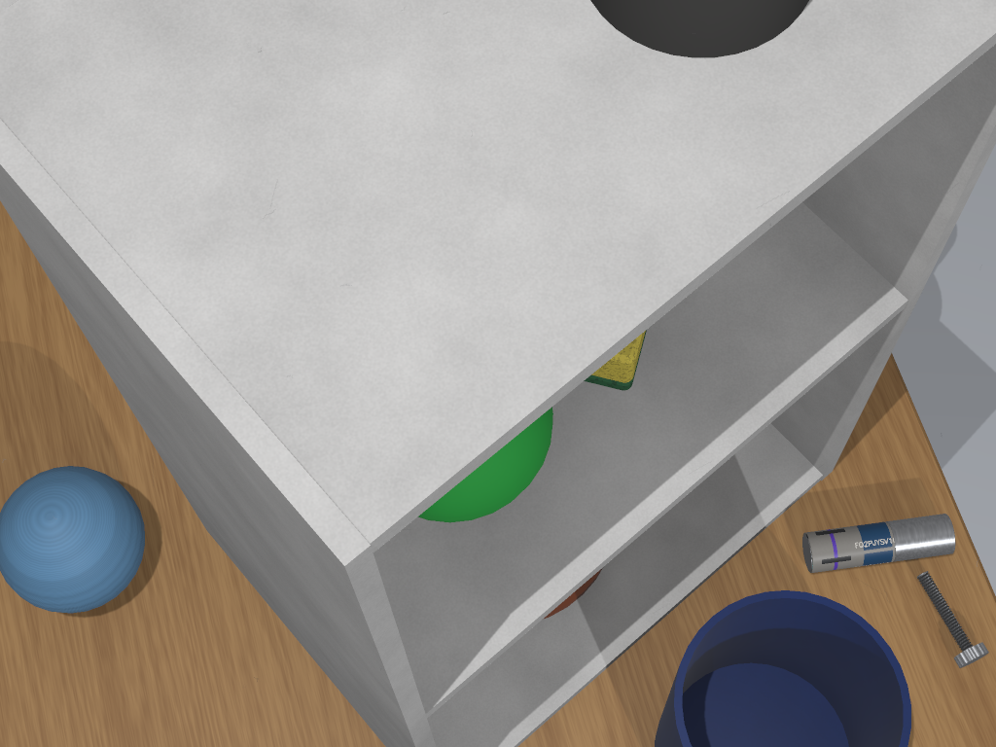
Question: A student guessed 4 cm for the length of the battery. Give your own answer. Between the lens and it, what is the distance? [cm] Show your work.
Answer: Physical size ≈ 6.7 cm
Endpoints: (803, 553), (953, 533)
Size in pixels = sqrt((953 - 803)^2 + (553 - 533)^2) = 151 px
Focal length ≈ 1610 px
Distance from the camera = focal length * physical size / size in pixels = 1610 * 6.7 / 151 = 71.4 cm
